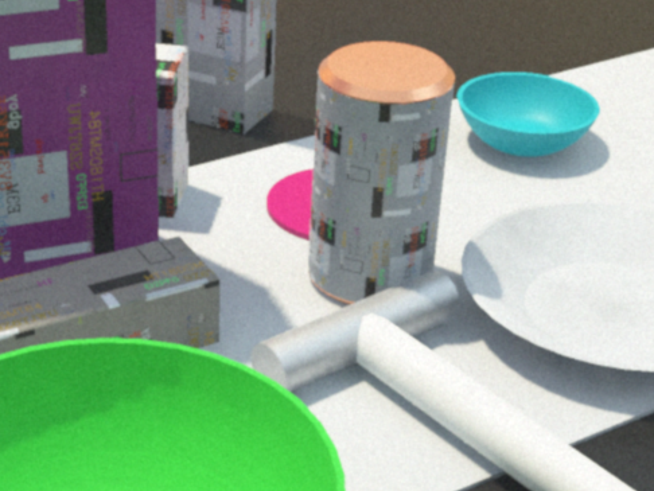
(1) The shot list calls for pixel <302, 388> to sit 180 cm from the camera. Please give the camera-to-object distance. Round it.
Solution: Around 66 cm.
